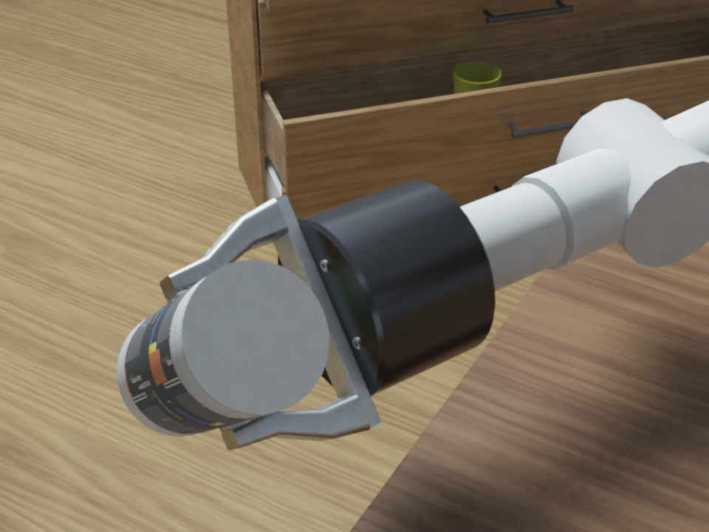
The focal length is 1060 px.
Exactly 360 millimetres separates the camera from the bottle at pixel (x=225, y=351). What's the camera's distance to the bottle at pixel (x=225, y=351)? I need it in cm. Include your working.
Distance from the camera ≈ 36.0 cm (given)
There's nothing to calculate: the depth is 36.0 cm.
